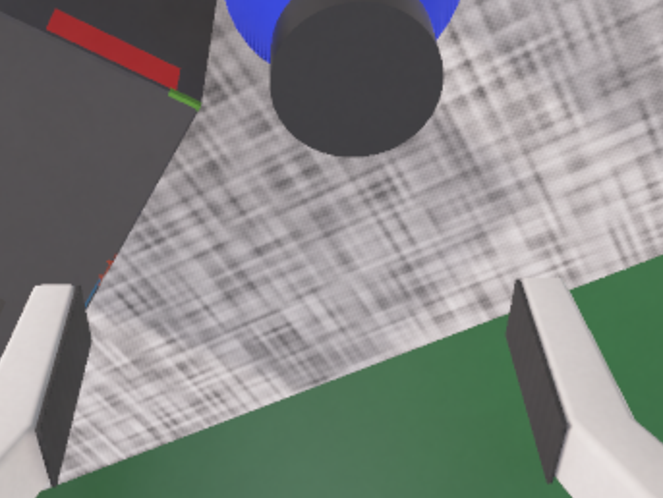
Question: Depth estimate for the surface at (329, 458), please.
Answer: ~1800 millimetres

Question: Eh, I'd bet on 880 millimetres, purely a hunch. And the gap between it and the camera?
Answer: ~1800 millimetres

